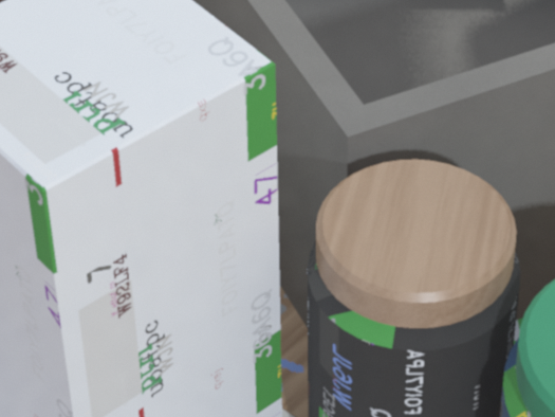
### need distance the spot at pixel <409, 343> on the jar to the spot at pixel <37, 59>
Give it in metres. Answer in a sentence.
From the spot at pixel <409, 343> on the jar to the spot at pixel <37, 59> it is 0.137 m.

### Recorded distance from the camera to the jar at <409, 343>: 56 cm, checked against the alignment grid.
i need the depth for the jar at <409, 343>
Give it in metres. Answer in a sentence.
The distance between the lens and the jar at <409, 343> is 0.56 m.

